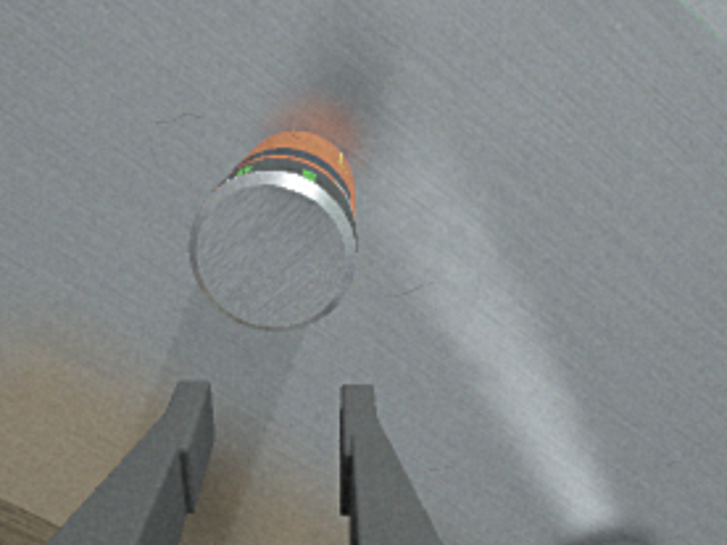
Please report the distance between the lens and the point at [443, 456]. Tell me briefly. Estimated at 41 cm.
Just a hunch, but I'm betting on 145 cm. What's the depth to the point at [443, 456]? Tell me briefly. Approximately 41 cm.
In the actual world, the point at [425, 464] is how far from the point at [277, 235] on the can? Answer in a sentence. My estimate is 25 cm.
